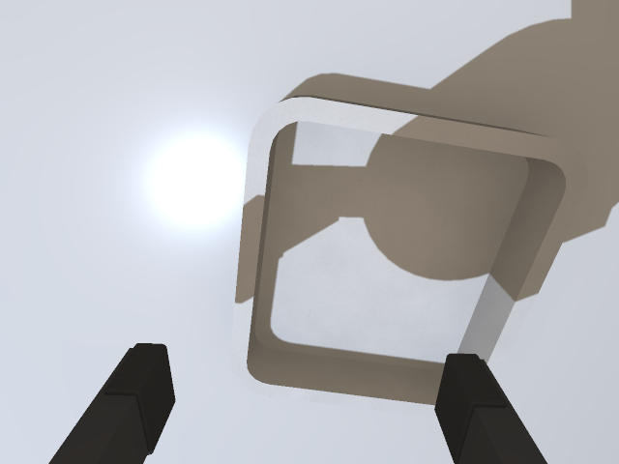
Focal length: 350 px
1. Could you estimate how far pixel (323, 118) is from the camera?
11.4 centimetres
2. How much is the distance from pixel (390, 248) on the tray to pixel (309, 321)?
5.4 centimetres
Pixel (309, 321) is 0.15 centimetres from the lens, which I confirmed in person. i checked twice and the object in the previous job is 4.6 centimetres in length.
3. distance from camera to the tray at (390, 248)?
15.7 centimetres
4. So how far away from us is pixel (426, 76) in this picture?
13.2 centimetres
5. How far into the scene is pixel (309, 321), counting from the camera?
About 17.3 centimetres, going by the photo. Is 0.15 centimetres a typo?
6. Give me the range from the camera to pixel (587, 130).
13.9 centimetres
